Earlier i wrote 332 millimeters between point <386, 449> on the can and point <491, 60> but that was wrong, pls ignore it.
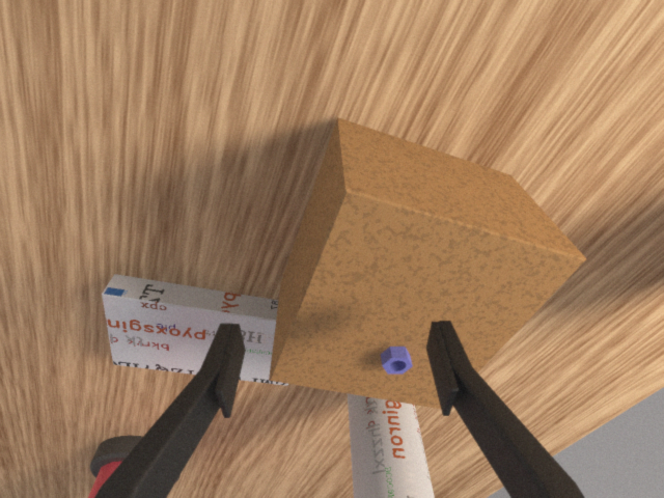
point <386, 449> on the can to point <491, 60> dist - 238 millimeters
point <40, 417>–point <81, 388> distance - 74 millimeters
